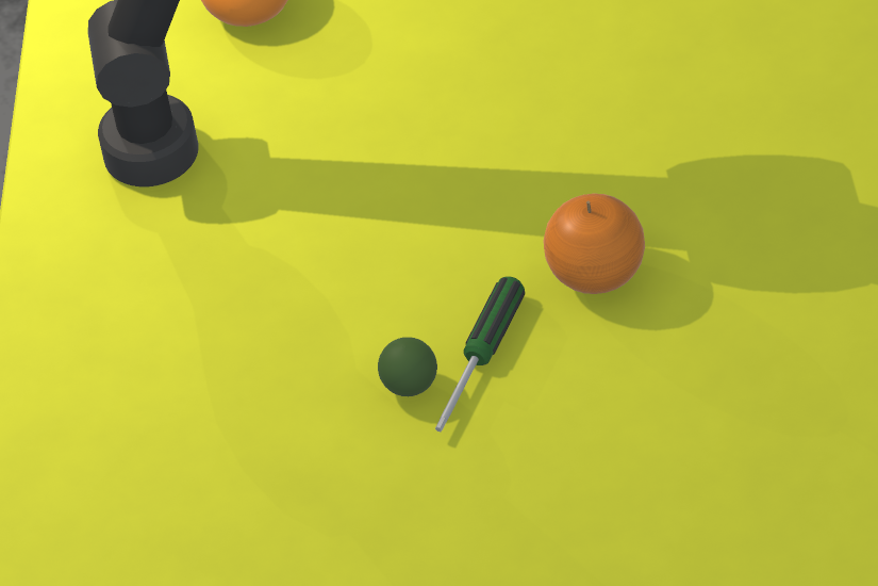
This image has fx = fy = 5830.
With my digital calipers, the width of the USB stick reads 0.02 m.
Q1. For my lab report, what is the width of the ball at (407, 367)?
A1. about 0.04 m

